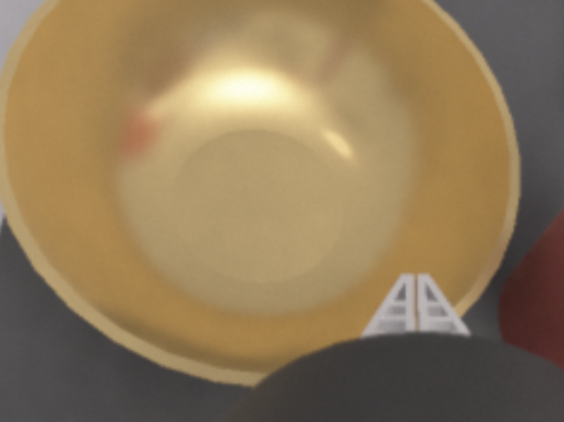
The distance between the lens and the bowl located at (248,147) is 26 cm.
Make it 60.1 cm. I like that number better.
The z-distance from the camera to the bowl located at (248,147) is 26 cm.
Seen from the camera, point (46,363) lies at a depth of 22.6 cm.
